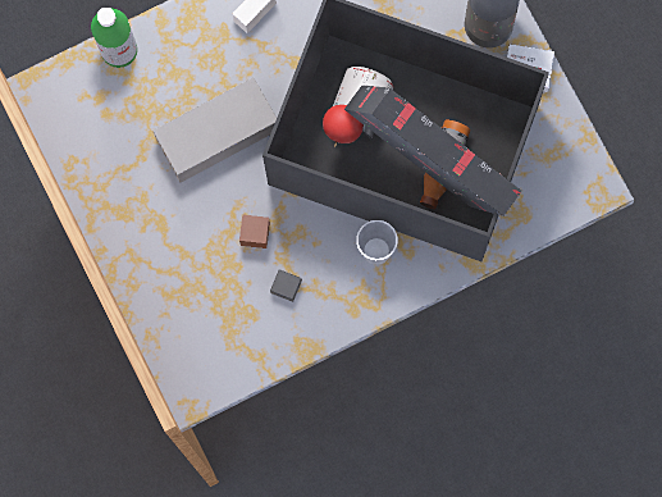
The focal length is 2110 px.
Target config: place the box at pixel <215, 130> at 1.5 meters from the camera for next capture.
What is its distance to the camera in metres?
3.7
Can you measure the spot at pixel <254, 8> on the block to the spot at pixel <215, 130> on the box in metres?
0.2
